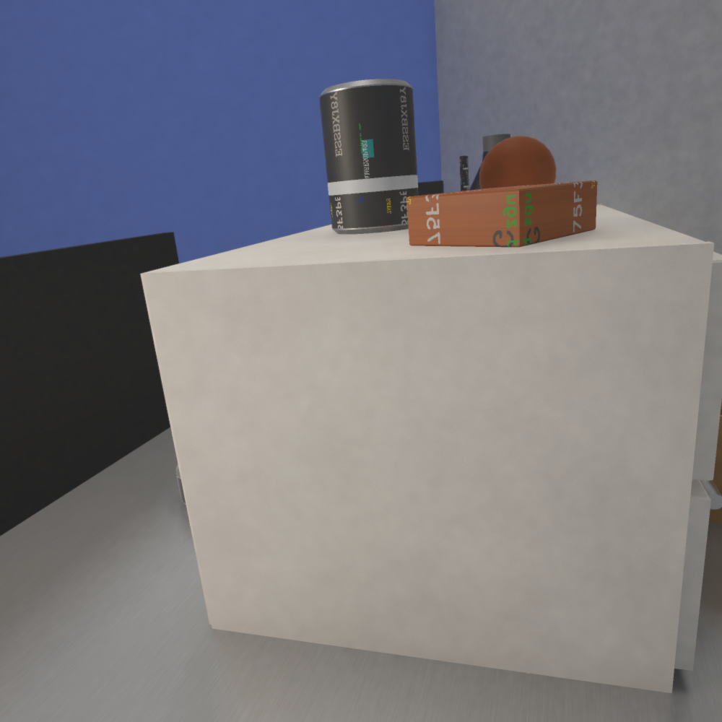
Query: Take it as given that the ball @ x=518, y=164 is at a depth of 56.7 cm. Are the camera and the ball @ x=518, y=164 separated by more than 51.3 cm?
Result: Yes
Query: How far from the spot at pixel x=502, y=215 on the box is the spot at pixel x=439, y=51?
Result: 540.4 cm
